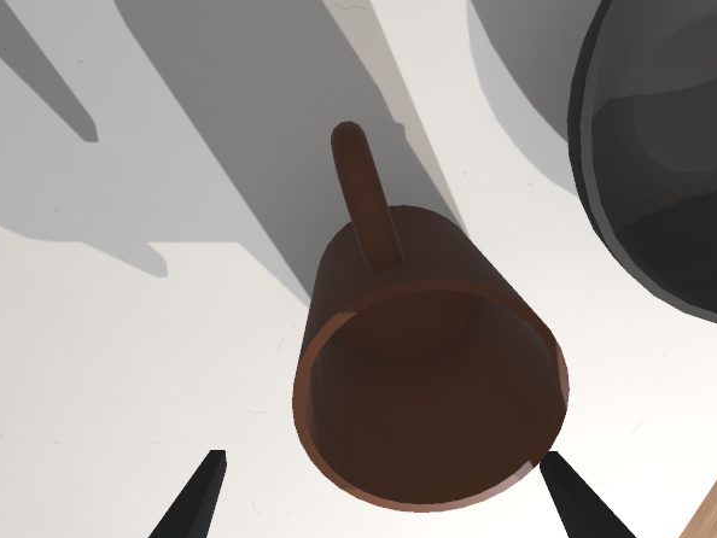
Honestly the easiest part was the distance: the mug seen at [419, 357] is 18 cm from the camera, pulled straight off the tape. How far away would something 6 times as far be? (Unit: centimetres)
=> 108 centimetres
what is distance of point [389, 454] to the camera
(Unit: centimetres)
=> 13 centimetres
